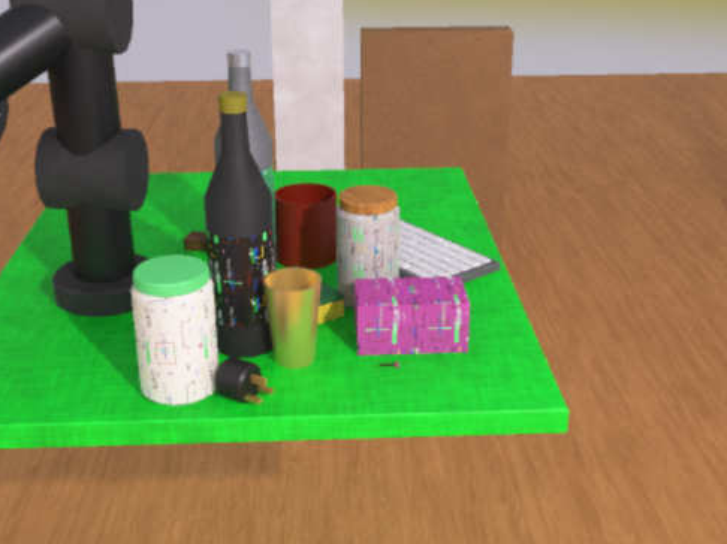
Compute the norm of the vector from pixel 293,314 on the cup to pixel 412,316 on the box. 14 cm.
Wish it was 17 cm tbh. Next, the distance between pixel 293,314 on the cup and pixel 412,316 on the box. 14 cm.
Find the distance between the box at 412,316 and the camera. 115 cm.
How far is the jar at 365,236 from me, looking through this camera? 122 cm.
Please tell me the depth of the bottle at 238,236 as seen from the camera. 110 cm.
